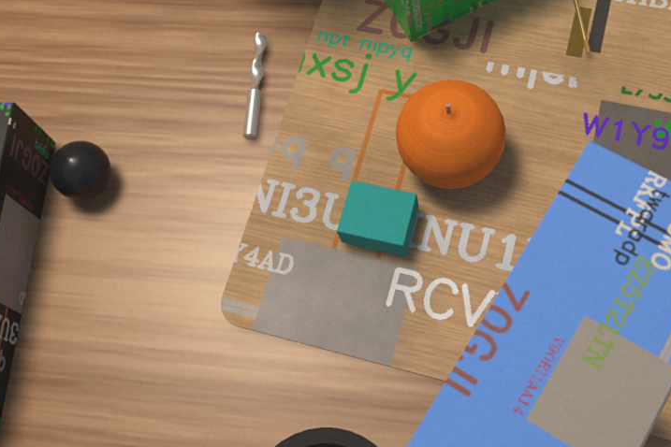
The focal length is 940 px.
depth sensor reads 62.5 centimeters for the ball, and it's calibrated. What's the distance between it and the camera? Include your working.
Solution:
Depth = 62.5 cm (as stated)
No estimate is needed, so the answer is 62.5 cm.
